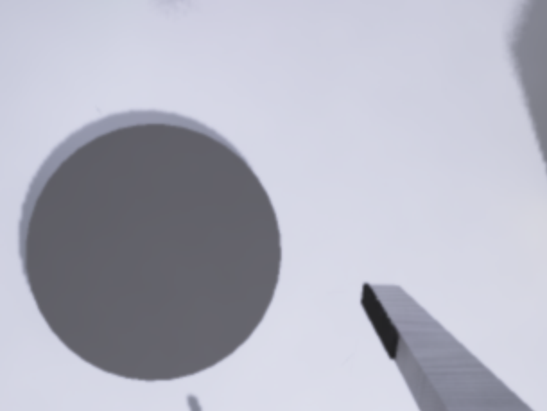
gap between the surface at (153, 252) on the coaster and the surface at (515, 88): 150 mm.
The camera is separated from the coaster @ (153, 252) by 230 mm.
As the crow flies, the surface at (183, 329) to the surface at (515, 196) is 134 mm.
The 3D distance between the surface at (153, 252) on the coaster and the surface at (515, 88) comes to 150 mm.
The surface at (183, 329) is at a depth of 232 mm.
